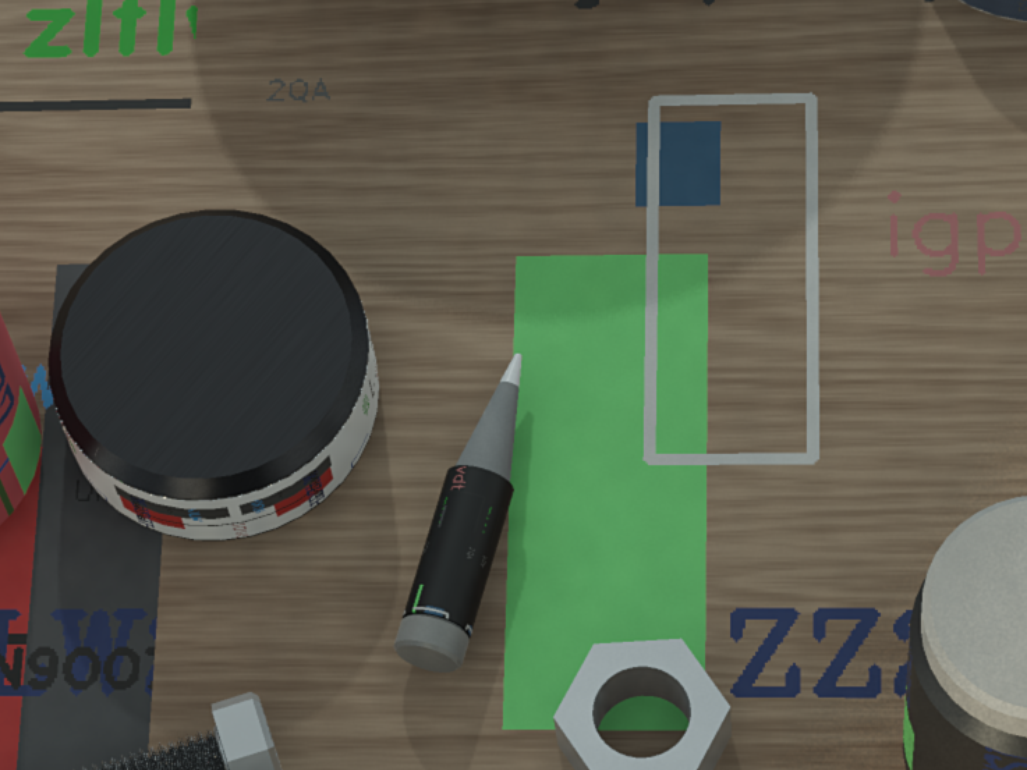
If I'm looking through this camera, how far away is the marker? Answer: The camera depth at the marker is 40.1 inches.
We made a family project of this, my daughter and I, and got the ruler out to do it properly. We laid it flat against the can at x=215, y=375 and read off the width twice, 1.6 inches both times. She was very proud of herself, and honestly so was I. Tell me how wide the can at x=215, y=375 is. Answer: The physical width of the can at x=215, y=375 comes out to 1.6 inches.
